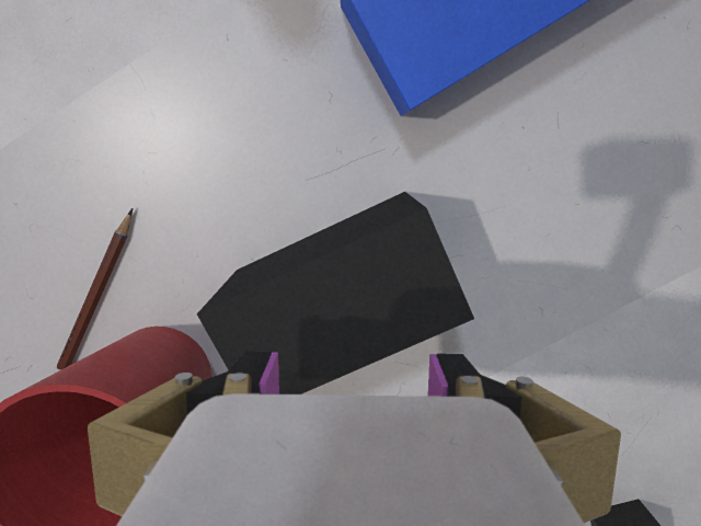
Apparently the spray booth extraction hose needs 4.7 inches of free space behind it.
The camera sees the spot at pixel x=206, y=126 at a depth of 10.2 inches.
